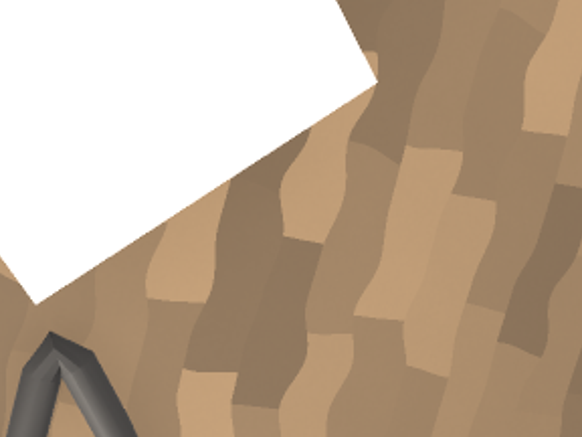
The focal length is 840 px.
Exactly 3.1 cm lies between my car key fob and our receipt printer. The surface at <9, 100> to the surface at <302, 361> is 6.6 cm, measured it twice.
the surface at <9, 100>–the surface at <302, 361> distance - 6.6 cm.
